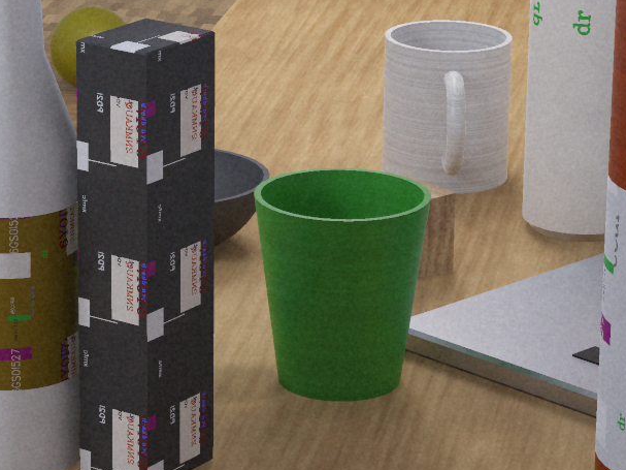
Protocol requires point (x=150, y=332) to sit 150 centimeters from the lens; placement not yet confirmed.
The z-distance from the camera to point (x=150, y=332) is 125 centimeters.
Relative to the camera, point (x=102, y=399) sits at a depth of 128 centimeters.
